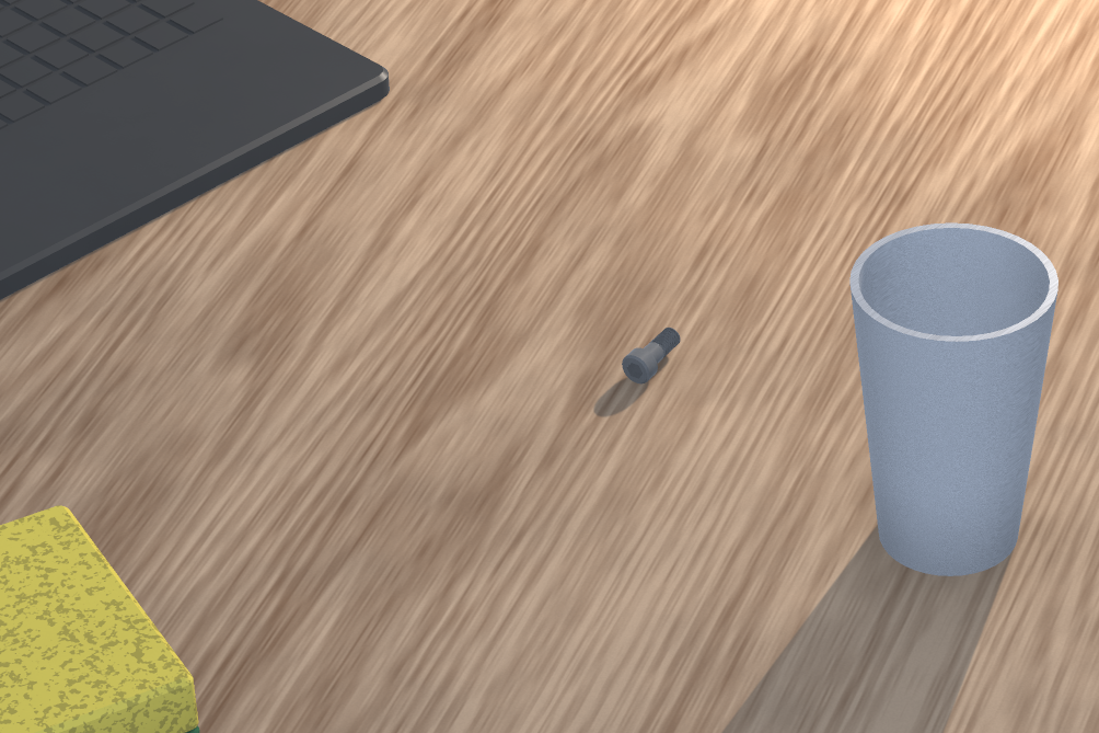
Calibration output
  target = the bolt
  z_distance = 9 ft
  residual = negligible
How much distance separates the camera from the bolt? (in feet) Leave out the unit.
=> 9
